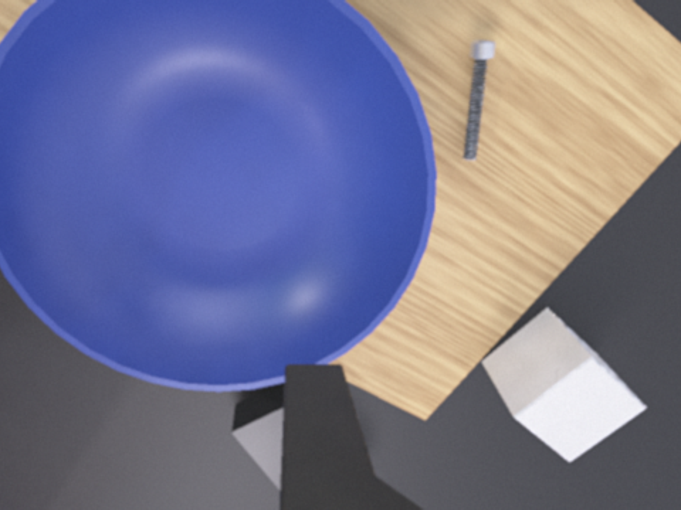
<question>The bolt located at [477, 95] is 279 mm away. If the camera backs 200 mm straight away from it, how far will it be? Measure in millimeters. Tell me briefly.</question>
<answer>That comes to 479 mm.</answer>
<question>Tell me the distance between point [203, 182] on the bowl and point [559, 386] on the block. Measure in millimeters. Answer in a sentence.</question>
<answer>As the crow flies, point [203, 182] on the bowl to point [559, 386] on the block is 233 mm.</answer>
